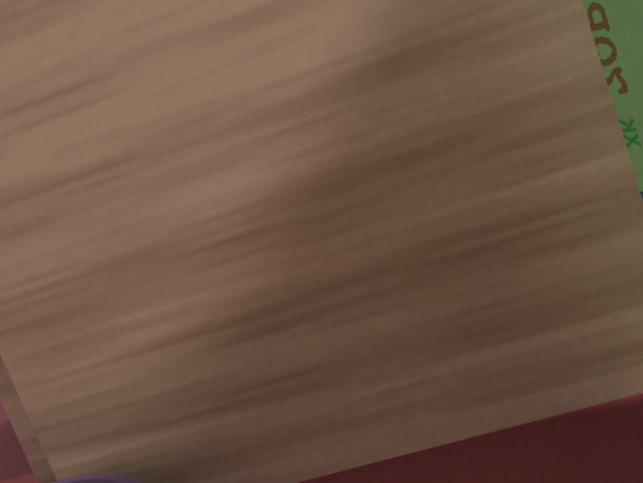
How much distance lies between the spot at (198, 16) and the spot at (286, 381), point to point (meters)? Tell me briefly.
~0.099 metres

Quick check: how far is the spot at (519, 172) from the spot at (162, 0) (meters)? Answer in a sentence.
The distance is about 0.099 metres.

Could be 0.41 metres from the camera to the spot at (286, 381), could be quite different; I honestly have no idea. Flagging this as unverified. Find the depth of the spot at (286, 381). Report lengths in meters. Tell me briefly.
About 0.276 metres.

